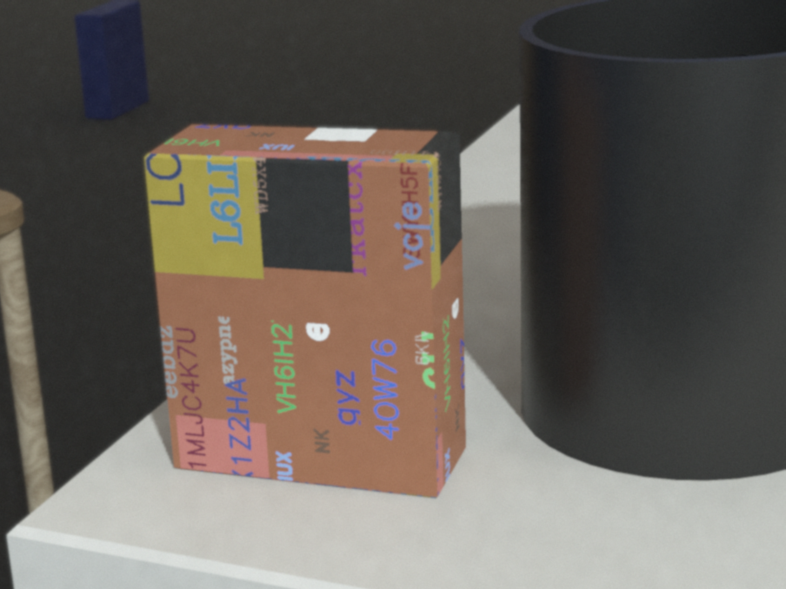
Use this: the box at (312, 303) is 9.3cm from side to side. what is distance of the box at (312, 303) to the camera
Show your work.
Actual size ≈ 9.3 cm (from the question)
Endpoints: (159, 314), (463, 308)
Size in the image = √((463 − 159)² + (314 − 308)²) = 304 px
Focal length ≈ 1610 px
Depth = focal length × actual size ÷ size in the image = 1610 × 9.3 ÷ 304 = 49.3 cm
